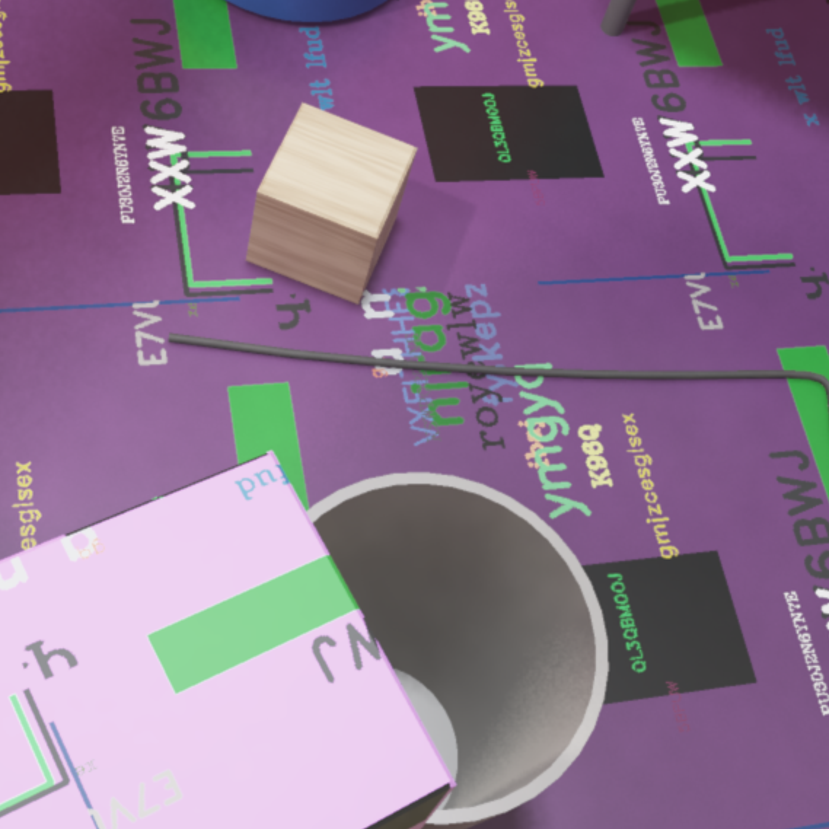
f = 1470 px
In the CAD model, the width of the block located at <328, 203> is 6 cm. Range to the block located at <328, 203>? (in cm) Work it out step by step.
Real span ≈ 6.0 cm (your figure)
Edges: (265, 178), (391, 227)
Span in the image = sqrt((391 - 265)^2 + (227 - 178)^2) = 135 px
Distance = focal length * real span / span in the image = 1470 * 6.0 / 135 = 65.3 cm
